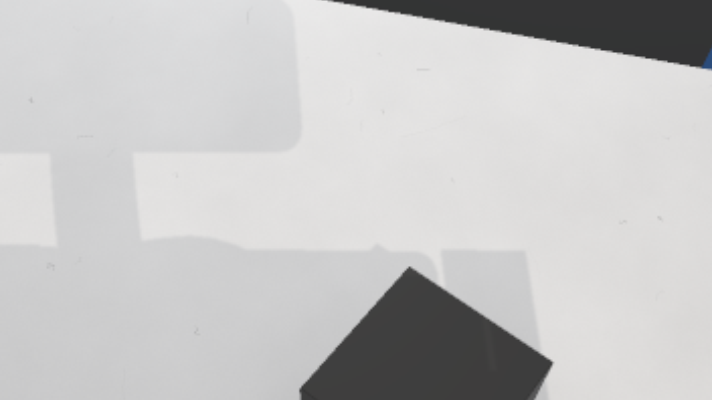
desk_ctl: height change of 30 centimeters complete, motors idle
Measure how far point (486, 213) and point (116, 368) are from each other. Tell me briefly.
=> Measured in 3D, the distance from point (486, 213) to point (116, 368) is 12.9 centimeters.
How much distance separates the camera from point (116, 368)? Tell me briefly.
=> The distance between the lens and point (116, 368) is 26.1 centimeters.
